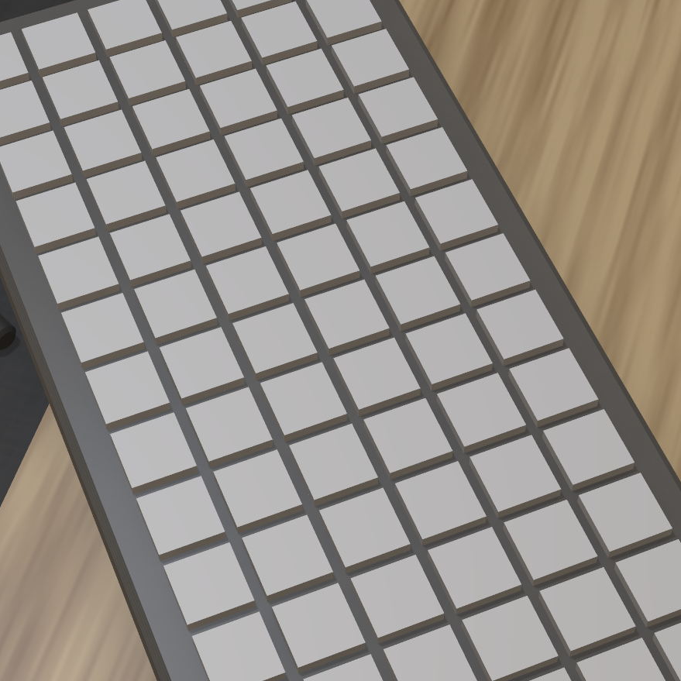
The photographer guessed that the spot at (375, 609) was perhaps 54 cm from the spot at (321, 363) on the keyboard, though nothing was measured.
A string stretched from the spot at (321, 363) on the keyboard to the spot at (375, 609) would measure 7 cm.
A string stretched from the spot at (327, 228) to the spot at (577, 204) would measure 7 cm.
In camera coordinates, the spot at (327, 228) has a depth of 51 cm.
